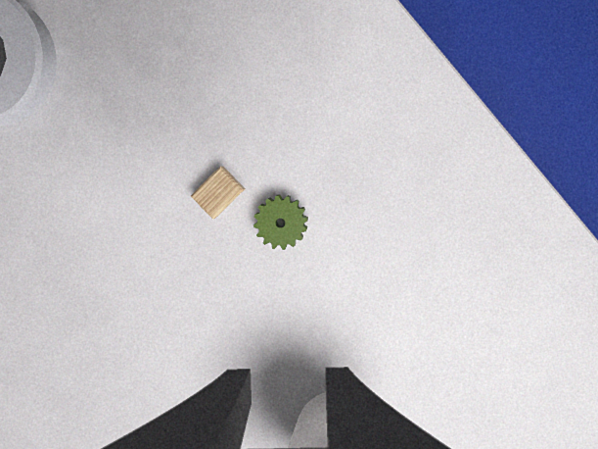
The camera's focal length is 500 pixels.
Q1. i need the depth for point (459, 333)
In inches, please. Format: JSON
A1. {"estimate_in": 14.1}

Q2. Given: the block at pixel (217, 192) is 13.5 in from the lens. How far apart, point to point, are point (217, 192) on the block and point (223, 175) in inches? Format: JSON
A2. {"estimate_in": 0.5}

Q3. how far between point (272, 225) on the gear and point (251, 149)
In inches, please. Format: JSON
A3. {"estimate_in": 2.2}

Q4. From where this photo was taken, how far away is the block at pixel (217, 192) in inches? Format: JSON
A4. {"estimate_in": 13.5}

